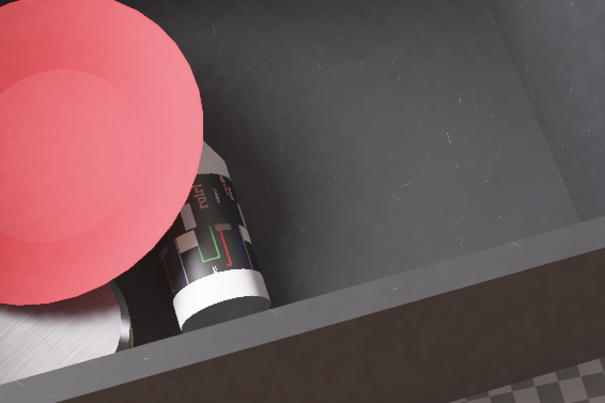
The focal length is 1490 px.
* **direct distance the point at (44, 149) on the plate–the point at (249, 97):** 5 inches
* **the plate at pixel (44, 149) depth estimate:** 30 inches
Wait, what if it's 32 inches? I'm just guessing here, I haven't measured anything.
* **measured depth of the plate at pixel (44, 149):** 30 inches
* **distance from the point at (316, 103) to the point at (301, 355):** 10 inches
